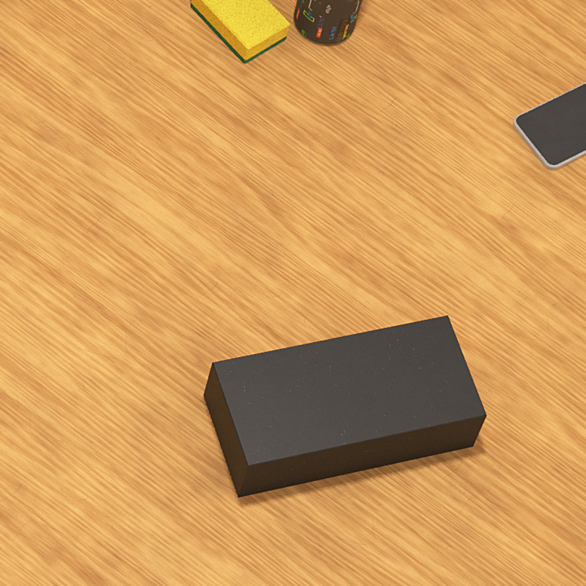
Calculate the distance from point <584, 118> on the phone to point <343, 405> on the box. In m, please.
About 0.49 metres
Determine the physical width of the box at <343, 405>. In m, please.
About 0.13 metres
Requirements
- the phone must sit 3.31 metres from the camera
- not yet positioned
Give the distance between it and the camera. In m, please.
About 3.1 metres
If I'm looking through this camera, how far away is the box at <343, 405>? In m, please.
About 2.8 metres
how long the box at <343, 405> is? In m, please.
About 0.25 metres
